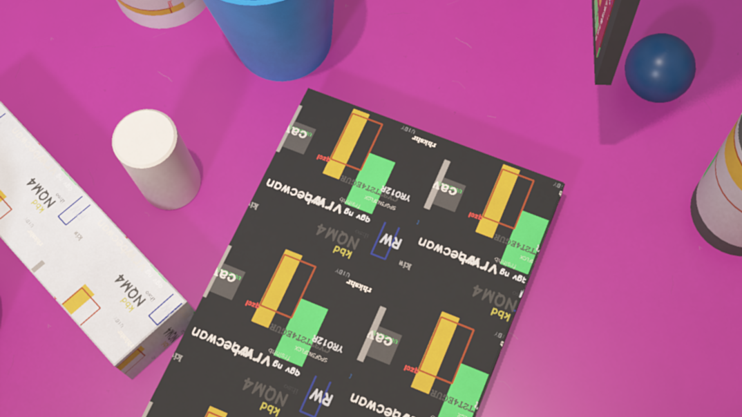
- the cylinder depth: 54 cm
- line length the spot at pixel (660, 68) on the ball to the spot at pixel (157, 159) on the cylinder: 27.6 cm
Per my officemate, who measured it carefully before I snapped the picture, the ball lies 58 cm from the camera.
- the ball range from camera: 58 cm
